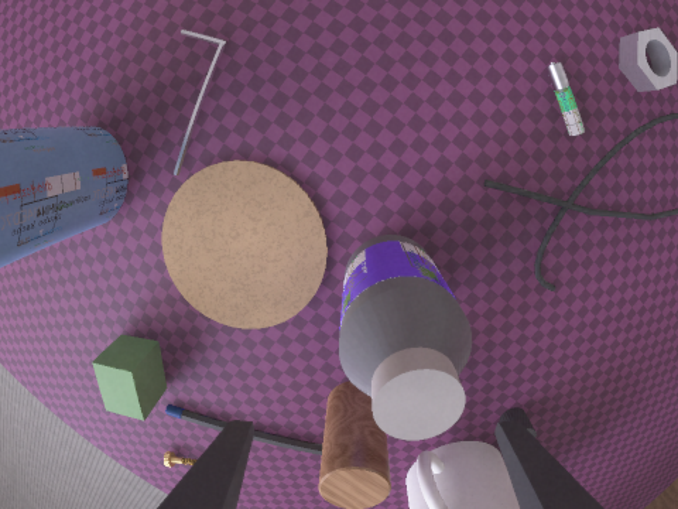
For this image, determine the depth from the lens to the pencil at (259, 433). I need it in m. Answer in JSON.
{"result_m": 0.259}
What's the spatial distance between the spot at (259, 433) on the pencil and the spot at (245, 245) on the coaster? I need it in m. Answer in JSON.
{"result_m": 0.145}
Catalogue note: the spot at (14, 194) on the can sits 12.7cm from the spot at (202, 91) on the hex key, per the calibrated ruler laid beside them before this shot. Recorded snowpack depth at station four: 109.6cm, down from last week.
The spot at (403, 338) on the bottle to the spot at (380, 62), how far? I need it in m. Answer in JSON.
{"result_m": 0.16}
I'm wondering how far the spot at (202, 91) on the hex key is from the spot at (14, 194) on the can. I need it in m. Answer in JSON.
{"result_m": 0.127}
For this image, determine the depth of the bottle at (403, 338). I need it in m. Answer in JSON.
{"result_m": 0.134}
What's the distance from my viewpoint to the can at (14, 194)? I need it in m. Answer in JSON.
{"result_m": 0.126}
